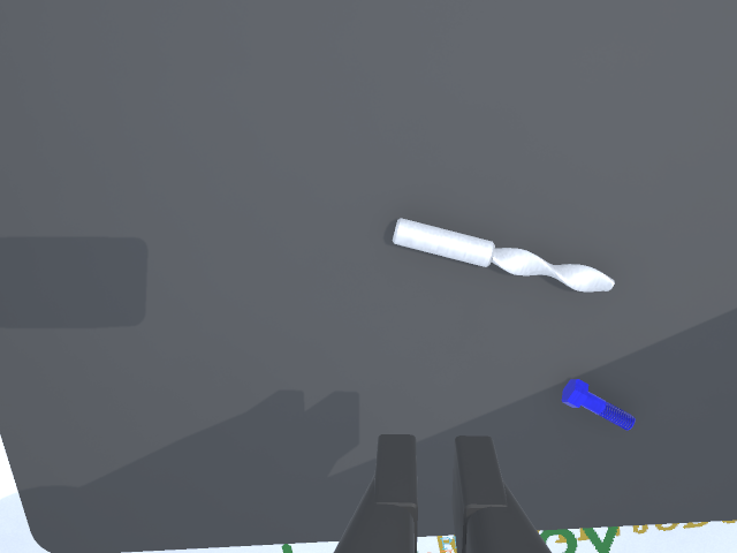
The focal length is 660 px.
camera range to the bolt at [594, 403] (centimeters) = 24
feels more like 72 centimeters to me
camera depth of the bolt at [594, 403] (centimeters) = 24
